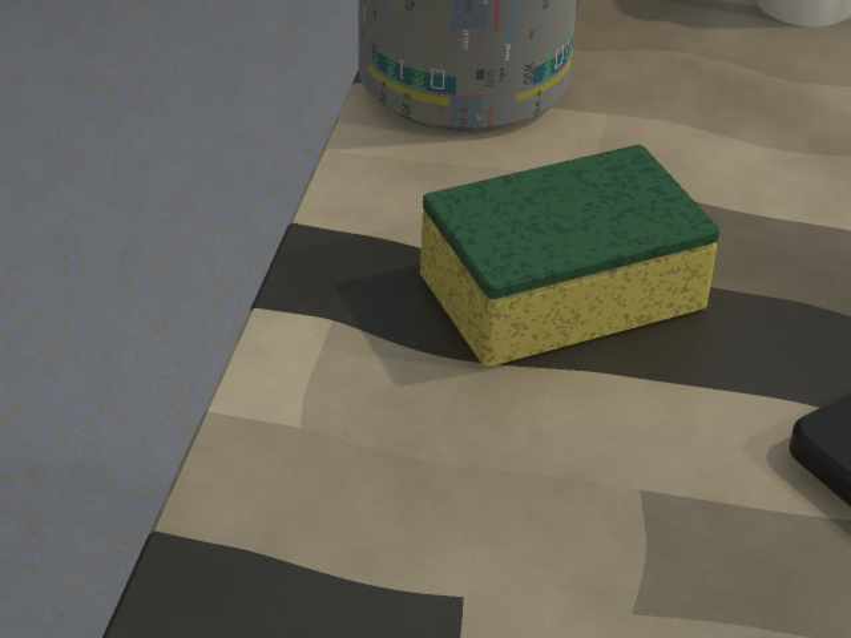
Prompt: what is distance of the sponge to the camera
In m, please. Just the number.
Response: 0.588

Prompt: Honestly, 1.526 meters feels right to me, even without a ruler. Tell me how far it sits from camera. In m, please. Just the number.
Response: 0.588

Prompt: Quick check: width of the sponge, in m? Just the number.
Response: 0.066

